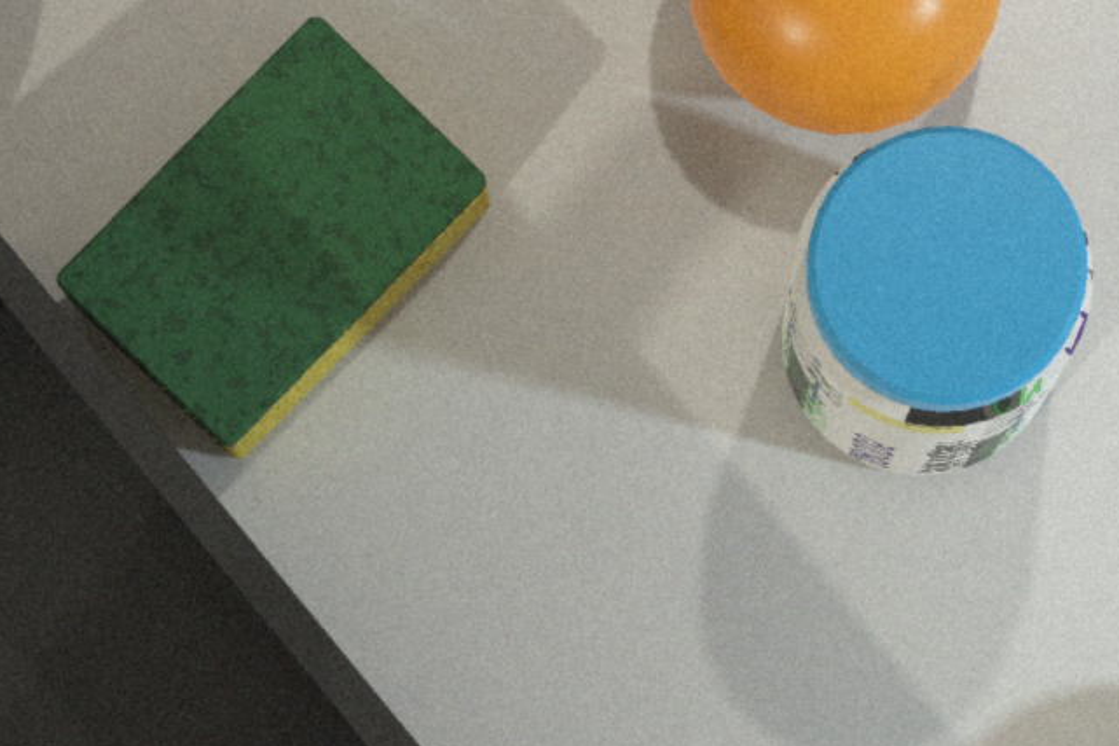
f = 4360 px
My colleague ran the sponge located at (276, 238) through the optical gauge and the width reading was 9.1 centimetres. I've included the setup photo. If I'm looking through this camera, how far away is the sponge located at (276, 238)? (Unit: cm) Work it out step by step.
True size = 9.1 cm, as given
Edges: (184, 146), (370, 328)
Apparent size = sqrt((370 - 184)**2 + (328 - 146)**2) = 260 px
Depth = focal length * true size / apparent size = 4360 * 9.1 / 260 = 152.6 cm
